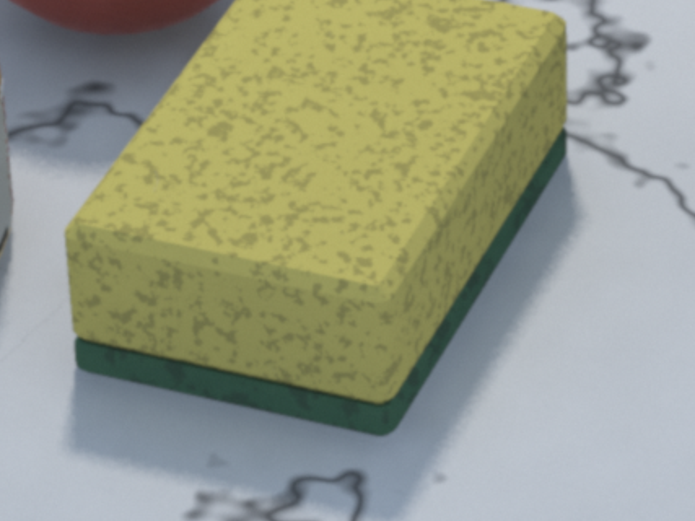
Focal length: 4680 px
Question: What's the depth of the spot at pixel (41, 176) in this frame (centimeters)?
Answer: Around 81.9 cm.

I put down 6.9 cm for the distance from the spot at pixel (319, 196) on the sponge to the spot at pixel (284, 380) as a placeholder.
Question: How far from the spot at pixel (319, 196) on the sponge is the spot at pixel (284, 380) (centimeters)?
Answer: Approximately 3.1 cm.

